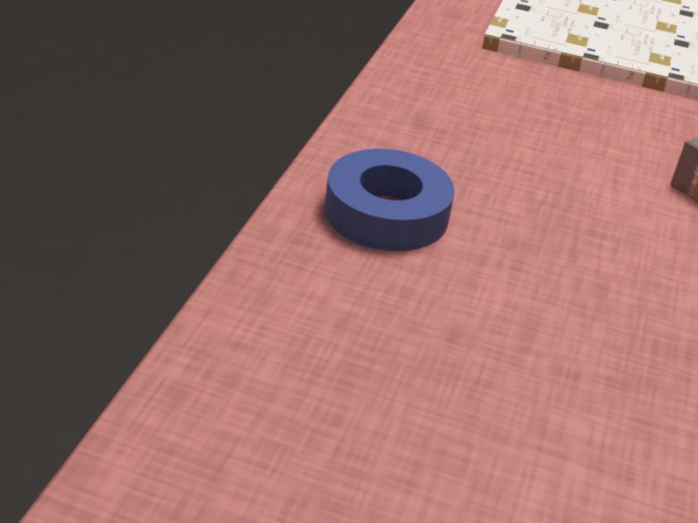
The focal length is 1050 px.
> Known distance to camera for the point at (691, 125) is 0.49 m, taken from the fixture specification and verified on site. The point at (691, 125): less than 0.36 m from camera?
no
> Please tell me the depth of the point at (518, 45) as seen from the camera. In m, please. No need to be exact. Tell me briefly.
0.52 m.
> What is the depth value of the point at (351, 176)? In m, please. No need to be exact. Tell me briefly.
The depth is 0.4 m.
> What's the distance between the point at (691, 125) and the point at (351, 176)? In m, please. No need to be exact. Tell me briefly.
0.18 m
